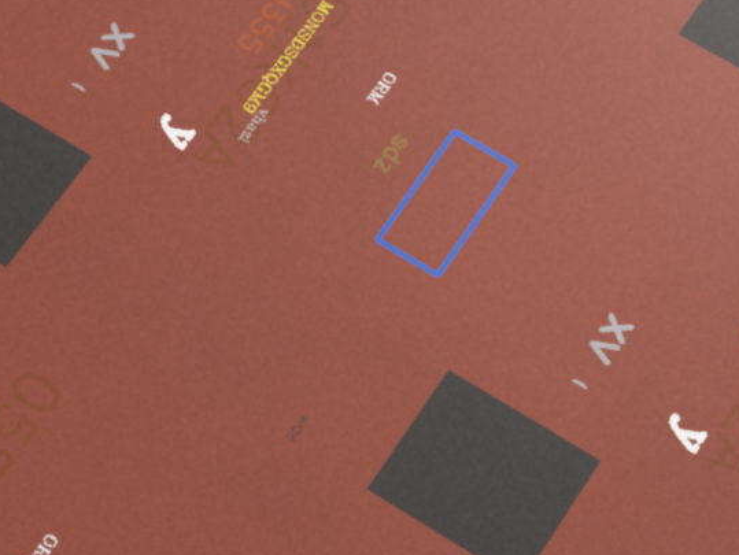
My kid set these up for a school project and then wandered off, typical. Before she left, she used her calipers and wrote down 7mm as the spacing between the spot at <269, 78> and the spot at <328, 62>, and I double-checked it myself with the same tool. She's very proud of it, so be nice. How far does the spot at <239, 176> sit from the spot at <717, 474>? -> About 62mm
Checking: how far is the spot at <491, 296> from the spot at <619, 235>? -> About 16mm
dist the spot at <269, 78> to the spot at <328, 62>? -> 7mm
